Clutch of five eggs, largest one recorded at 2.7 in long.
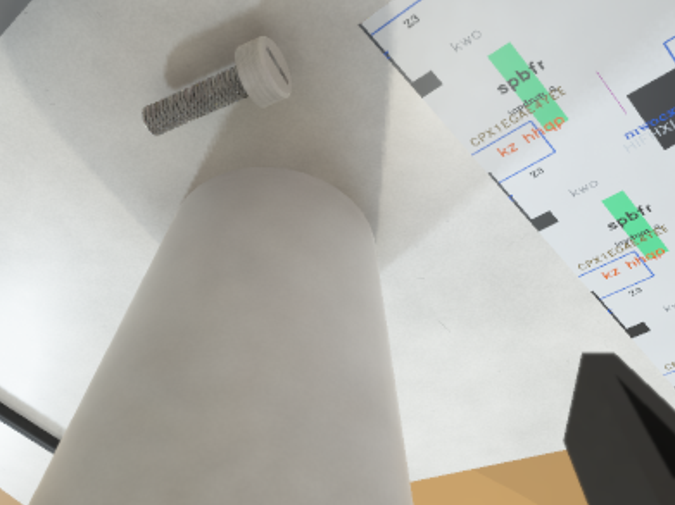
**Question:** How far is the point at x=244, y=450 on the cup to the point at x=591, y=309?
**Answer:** Somewhere around 5.6 in.

